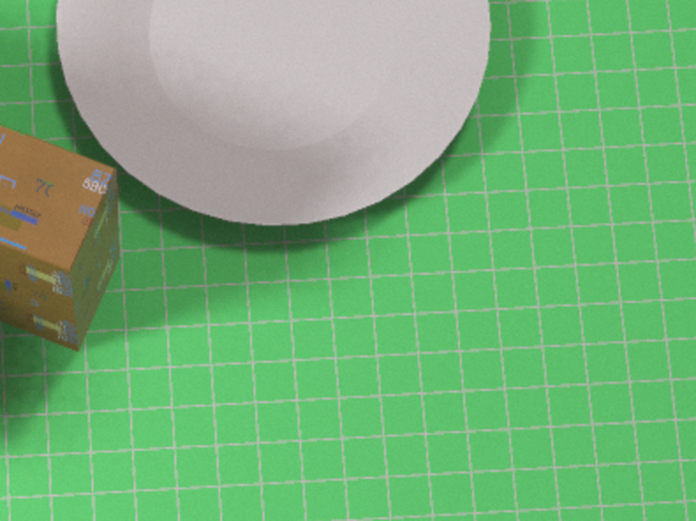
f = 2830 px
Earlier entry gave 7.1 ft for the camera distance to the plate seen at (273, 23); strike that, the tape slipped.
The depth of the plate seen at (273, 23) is 5.1 ft.
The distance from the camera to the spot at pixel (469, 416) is 4.9 ft.
